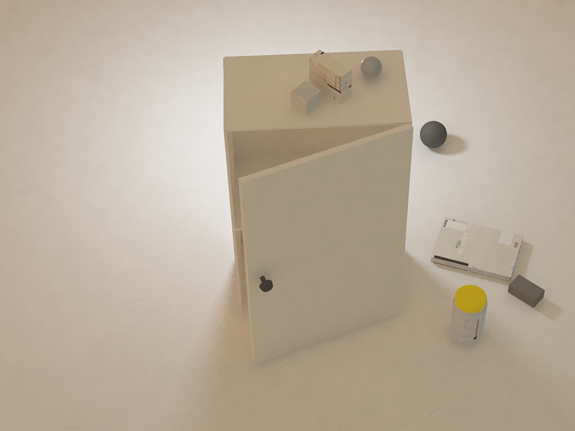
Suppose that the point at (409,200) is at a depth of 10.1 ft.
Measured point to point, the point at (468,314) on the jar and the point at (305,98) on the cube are 2.1 ft apart.
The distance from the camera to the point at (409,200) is 10.1 ft.
